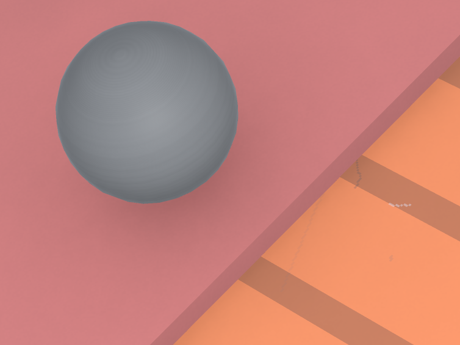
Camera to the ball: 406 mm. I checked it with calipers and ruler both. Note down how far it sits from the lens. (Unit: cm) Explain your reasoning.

Distance = 40.6 cm (from the question)
Answer: 40.6 cm
